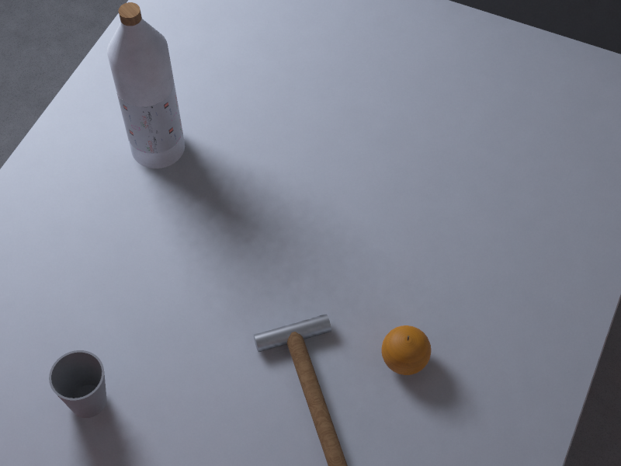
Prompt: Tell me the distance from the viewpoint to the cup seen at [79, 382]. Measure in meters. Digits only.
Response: 1.48

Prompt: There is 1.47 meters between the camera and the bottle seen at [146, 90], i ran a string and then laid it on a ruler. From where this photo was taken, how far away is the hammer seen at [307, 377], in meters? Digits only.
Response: 1.4

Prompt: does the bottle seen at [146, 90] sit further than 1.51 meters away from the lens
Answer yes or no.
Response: No

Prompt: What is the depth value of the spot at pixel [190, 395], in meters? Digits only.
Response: 1.42

